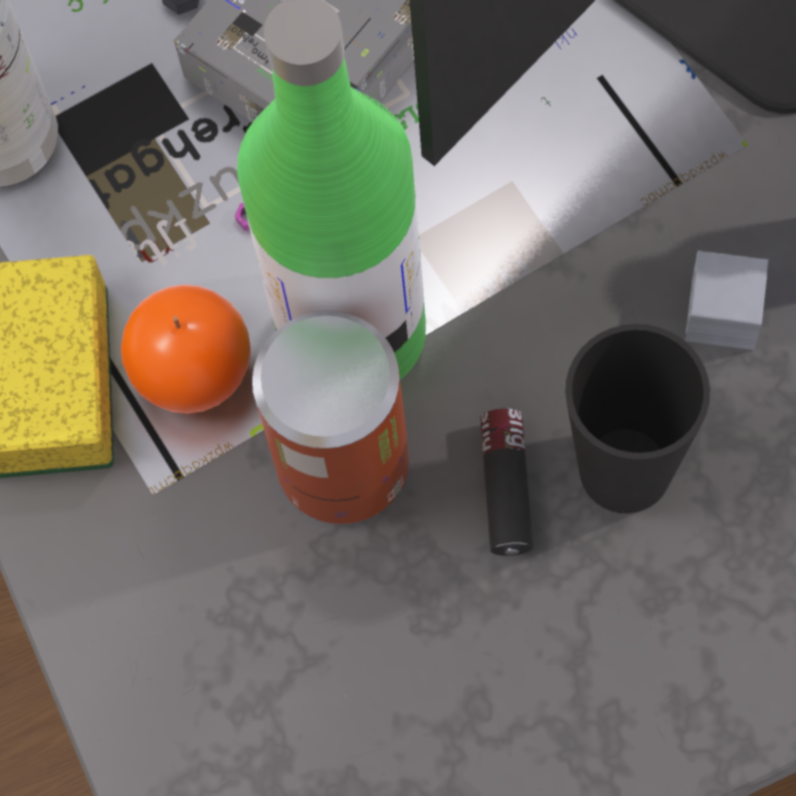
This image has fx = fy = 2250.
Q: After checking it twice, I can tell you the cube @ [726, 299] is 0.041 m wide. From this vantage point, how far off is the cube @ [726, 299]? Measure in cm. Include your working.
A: Actual span = 4.1 cm (your figure)
Edge pixels: (691, 296), (763, 305)
Apparent span = √((763 - 691)² + (305 - 296)²) = 73 px
Depth = focal length × actual span / apparent span = 2250 × 4.1 / 73 = 126.4 cm
